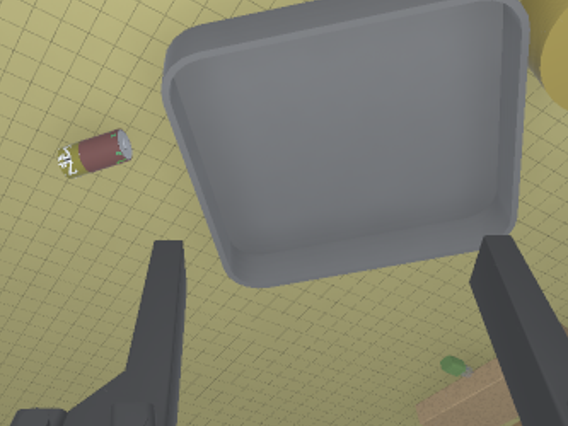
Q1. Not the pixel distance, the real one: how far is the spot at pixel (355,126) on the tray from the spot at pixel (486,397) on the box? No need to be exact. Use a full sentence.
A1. The distance from the spot at pixel (355,126) on the tray to the spot at pixel (486,397) on the box is 42 cm.

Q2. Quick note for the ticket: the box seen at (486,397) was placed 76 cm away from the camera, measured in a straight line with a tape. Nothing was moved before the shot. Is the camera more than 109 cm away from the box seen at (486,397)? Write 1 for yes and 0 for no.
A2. 0

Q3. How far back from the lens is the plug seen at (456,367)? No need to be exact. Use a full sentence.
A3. The depth of the plug seen at (456,367) is 73 cm.

